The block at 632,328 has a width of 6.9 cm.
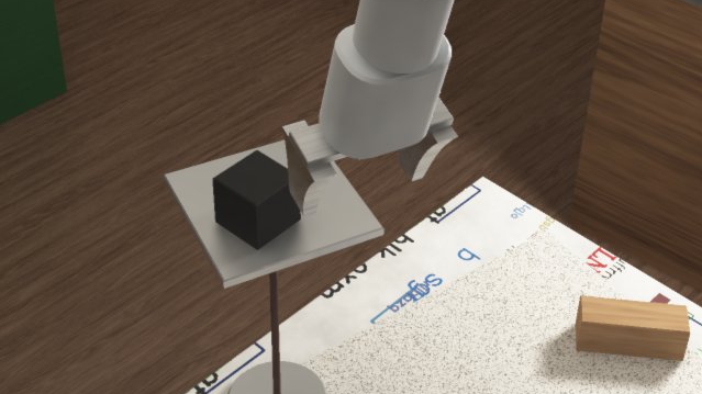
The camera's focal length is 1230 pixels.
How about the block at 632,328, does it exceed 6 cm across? Yes
